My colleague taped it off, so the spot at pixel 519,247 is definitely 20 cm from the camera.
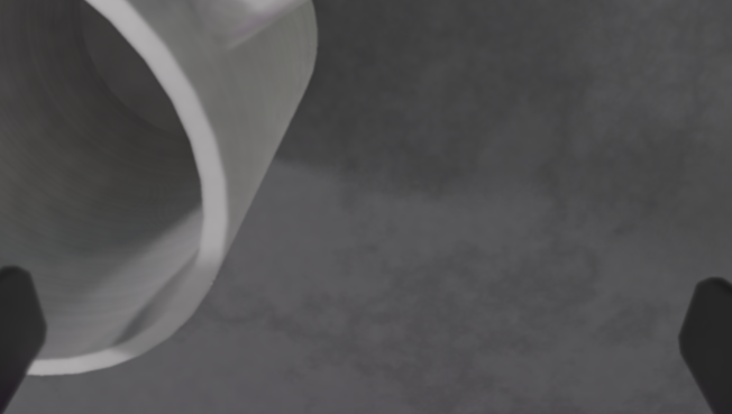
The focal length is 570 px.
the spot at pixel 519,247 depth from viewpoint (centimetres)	20
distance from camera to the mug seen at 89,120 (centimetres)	15.9
